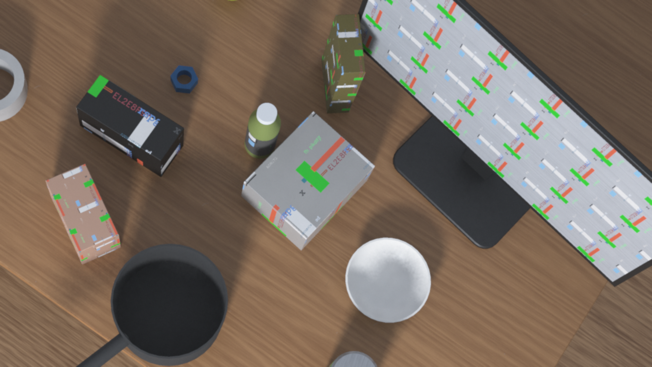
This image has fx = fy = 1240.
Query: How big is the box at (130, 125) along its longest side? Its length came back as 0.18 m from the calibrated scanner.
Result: 0.18 m.
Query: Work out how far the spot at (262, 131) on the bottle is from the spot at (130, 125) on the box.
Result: 0.22 m.
